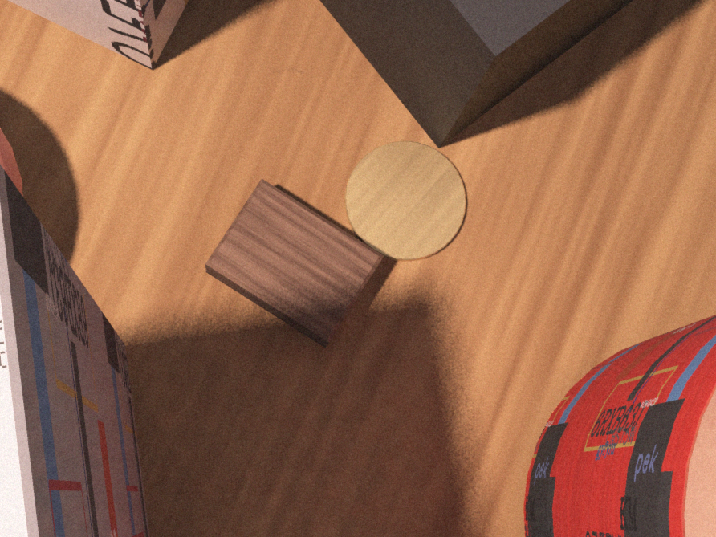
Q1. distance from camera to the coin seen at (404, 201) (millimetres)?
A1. 295 millimeters.

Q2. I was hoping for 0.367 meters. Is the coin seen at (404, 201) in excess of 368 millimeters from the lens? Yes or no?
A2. No.

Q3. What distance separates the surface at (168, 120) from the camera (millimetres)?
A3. 295 millimeters.

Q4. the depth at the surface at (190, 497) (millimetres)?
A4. 284 millimeters.

